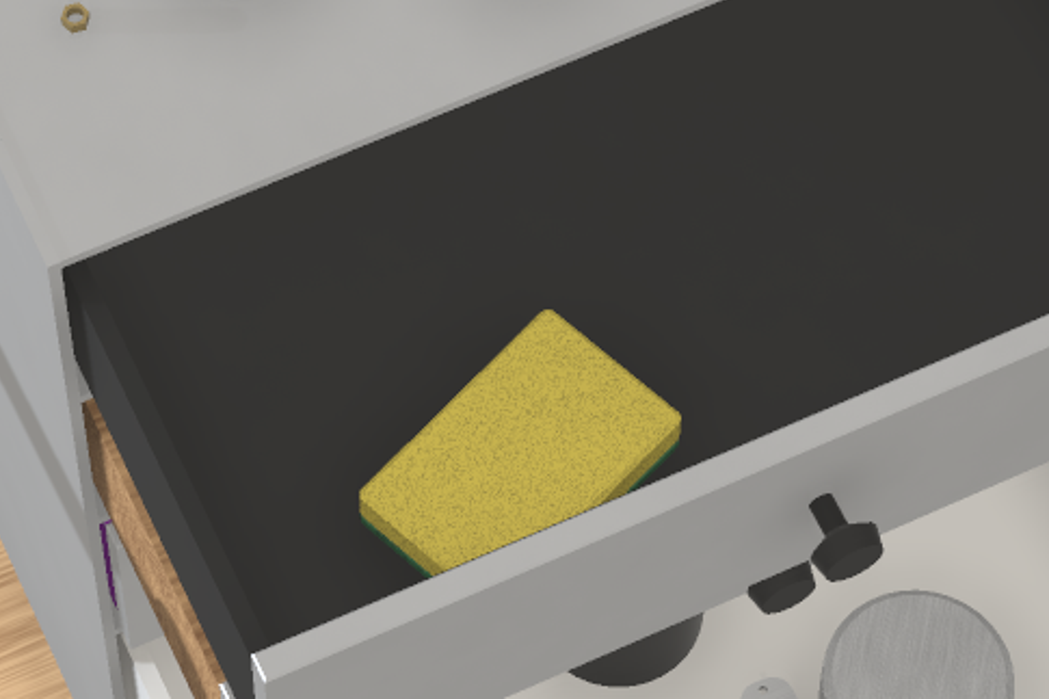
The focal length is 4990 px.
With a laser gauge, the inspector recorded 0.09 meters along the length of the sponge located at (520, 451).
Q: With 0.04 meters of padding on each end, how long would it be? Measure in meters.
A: 0.17 meters
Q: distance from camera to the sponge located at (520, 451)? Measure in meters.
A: 1.51 meters
